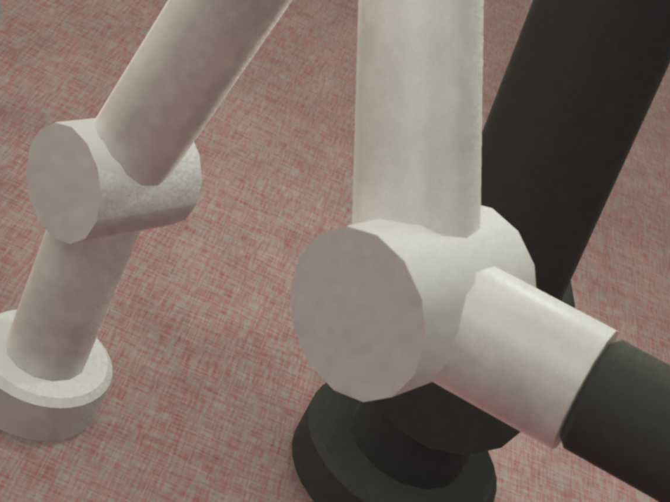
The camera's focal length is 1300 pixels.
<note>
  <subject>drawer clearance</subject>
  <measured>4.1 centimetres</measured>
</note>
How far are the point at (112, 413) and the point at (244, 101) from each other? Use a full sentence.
A string stretched from the point at (112, 413) to the point at (244, 101) would measure 44.5 centimetres.
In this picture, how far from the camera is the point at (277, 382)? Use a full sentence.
The point at (277, 382) is at a depth of 87.6 centimetres.
